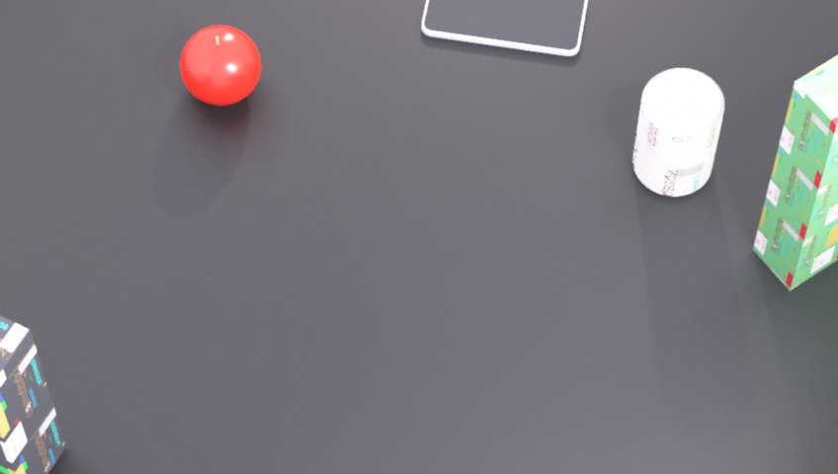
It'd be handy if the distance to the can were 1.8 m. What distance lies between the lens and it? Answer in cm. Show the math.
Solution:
Actual size ≈ 7.2 cm
Endpoints: (638, 124), (717, 140)
Size in the image = √((717 − 638)² + (140 − 124)²) = 81 px
Focal length ≈ 2290 px
Distance = focal length × actual size ÷ size in the image = 2290 × 7.2 ÷ 81 = 203.6 cm
